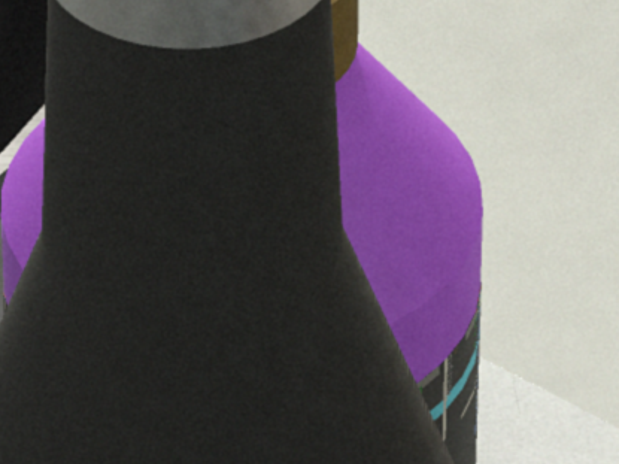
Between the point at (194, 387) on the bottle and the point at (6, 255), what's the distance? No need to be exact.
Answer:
15 cm
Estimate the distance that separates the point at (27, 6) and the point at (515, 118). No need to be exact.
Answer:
103 cm
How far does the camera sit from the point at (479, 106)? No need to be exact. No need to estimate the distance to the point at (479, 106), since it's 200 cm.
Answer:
200 cm
